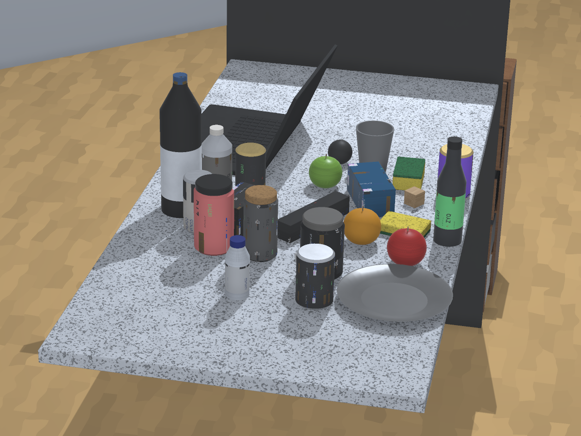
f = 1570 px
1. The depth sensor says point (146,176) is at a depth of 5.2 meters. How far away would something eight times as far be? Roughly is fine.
Going by the figure you gave, it's 41.6 meters.
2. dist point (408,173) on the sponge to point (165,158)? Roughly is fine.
0.6 meters
